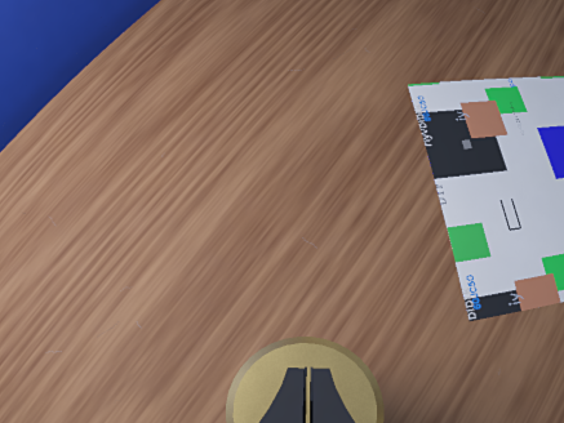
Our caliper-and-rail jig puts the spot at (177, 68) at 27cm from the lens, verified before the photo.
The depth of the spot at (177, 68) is 27cm.
